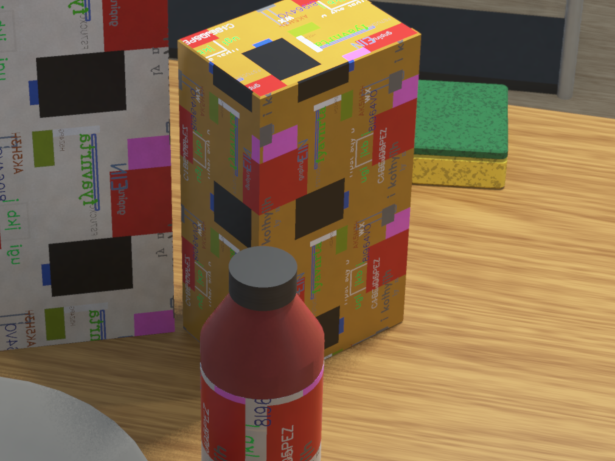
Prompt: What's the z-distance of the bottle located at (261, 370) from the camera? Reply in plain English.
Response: Along the camera's viewing axis, the bottle located at (261, 370) is 893 mm out.

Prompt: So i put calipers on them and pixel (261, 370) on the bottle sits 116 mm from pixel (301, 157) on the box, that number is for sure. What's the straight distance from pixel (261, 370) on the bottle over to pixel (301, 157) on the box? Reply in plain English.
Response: The segment joining pixel (261, 370) on the bottle and pixel (301, 157) on the box has a length of 116 mm.

